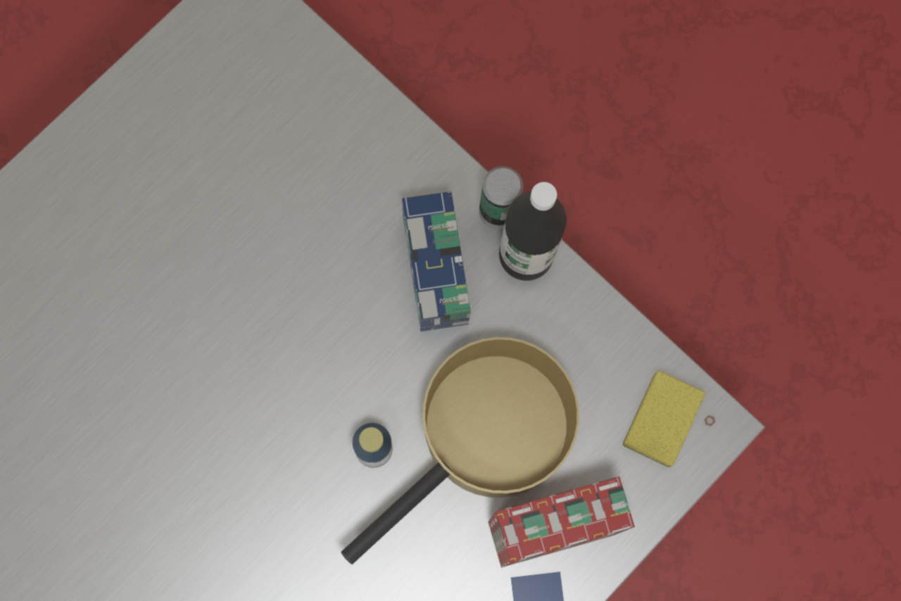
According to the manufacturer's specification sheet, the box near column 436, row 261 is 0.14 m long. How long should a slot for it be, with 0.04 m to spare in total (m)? 0.18 m
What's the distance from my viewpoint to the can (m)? around 1.53 m
